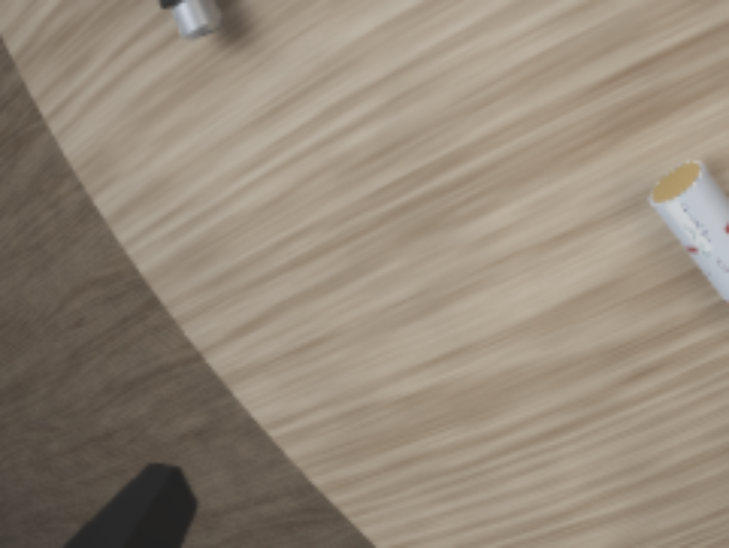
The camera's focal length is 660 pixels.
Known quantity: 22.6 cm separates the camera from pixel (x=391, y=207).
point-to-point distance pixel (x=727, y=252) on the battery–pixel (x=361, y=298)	13 cm.
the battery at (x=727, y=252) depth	18.3 cm.
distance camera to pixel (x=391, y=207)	22.6 cm.
